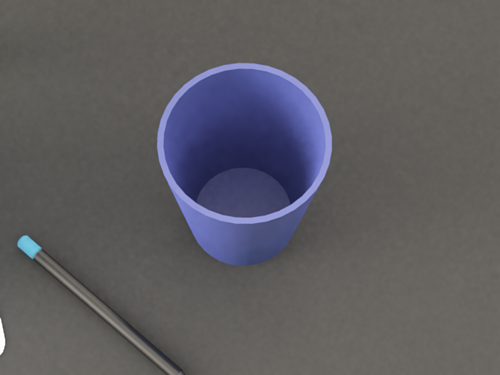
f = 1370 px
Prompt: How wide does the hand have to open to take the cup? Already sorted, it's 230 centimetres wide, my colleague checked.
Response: That 230 centimetres doesn't fit this picture. I'd estimate 8.4 centimetres.

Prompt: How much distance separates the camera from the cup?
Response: 75.3 centimetres

